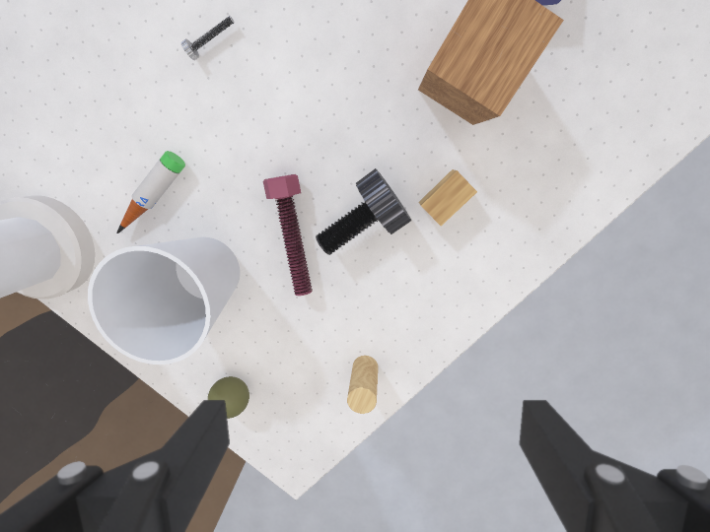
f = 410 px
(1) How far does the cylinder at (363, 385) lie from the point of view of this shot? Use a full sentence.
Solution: In camera coordinates, the cylinder at (363, 385) has a depth of 12.7in.
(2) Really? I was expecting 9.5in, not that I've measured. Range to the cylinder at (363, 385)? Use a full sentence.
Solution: The camera sees the cylinder at (363, 385) at a depth of 12.7in.
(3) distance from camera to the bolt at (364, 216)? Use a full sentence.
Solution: The distance from the camera to the bolt at (364, 216) is 12in.
